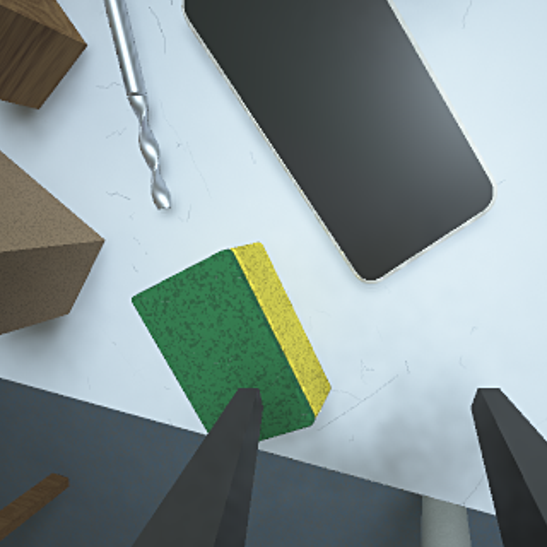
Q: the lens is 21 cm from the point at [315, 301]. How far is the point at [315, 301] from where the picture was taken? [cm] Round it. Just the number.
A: 21
